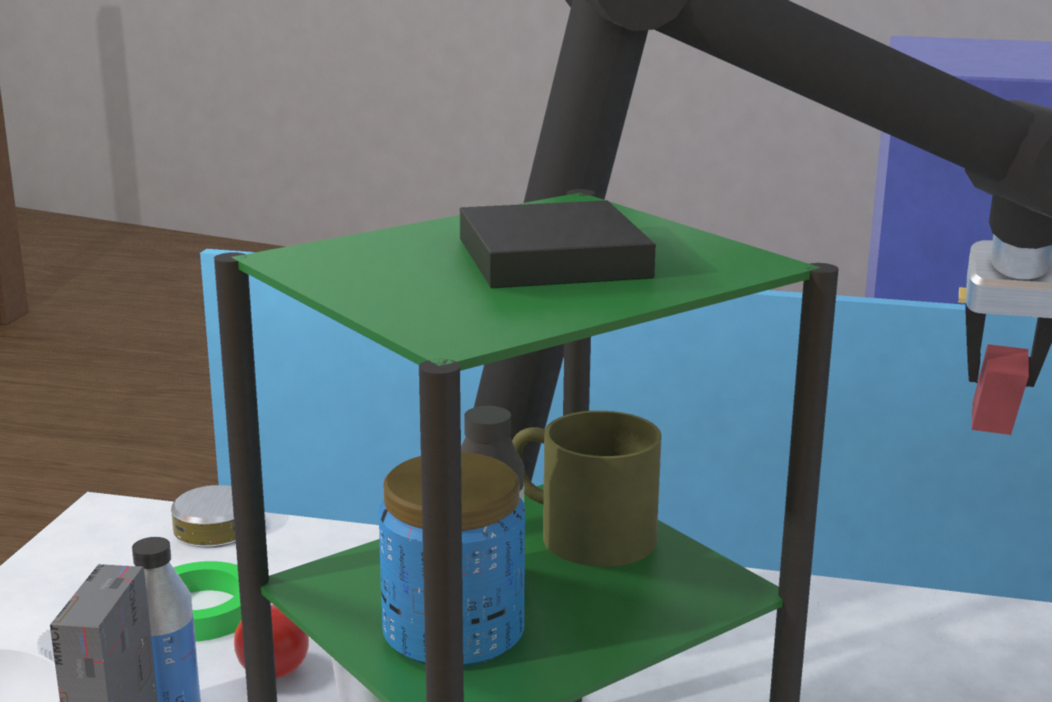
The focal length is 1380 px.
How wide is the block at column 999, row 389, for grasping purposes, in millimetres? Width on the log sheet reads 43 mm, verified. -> 43 mm
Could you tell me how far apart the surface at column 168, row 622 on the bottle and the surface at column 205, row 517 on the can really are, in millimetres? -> About 335 mm
